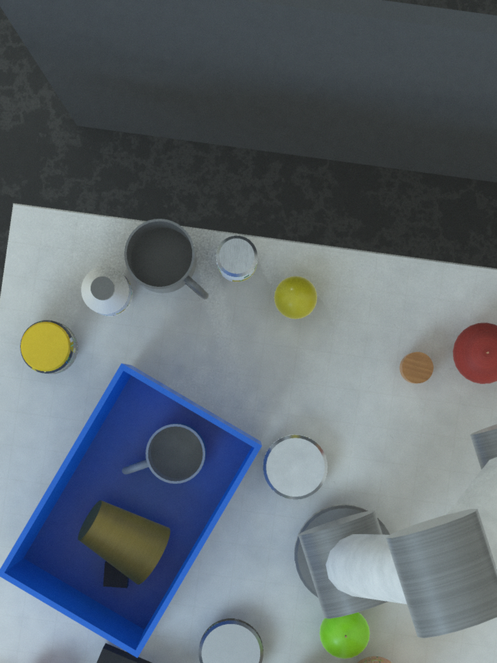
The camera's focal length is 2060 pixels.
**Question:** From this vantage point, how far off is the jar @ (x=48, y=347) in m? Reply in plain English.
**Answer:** The depth is 2.65 m.

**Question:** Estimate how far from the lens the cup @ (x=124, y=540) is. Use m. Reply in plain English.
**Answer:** 2.63 m from the camera.

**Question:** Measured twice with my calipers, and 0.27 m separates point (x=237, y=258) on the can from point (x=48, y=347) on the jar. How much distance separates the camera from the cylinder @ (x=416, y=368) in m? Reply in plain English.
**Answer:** It's 2.71 m away.

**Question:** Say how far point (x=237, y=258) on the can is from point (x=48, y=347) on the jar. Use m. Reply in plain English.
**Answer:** You said it's 0.27 m.

